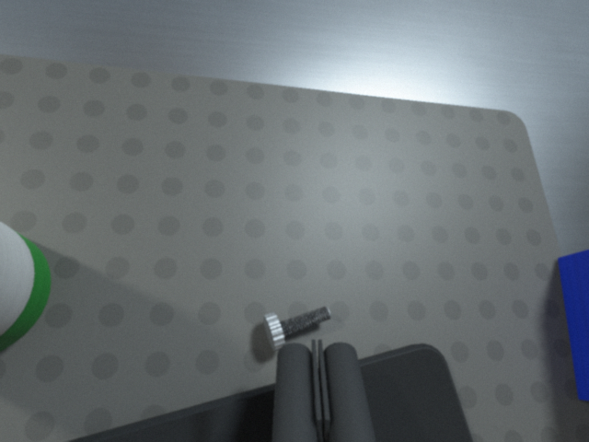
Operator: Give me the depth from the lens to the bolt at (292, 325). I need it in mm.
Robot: 147
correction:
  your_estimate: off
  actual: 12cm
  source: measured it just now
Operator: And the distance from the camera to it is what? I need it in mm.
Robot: 120
